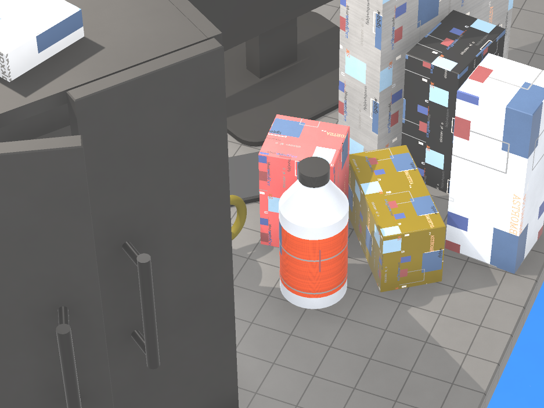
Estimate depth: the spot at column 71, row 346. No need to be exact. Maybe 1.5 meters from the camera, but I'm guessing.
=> 1.2 meters
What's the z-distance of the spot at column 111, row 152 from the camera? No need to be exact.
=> 1.2 meters
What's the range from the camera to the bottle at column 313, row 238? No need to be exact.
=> 1.5 meters
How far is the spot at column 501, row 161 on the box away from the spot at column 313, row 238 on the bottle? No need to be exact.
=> 0.2 meters
